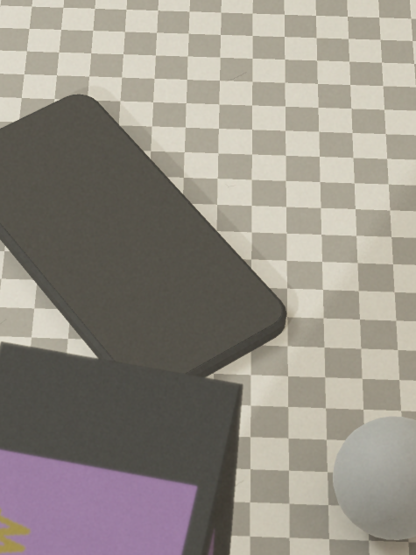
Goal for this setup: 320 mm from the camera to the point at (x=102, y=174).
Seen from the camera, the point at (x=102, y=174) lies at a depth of 768 mm.
